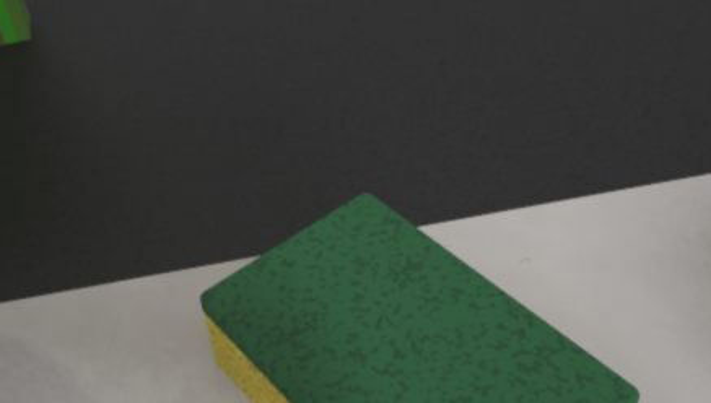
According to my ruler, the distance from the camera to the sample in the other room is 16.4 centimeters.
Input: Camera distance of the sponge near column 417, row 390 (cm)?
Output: 18.8 cm
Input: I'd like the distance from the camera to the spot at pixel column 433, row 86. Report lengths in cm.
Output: 167.9 cm
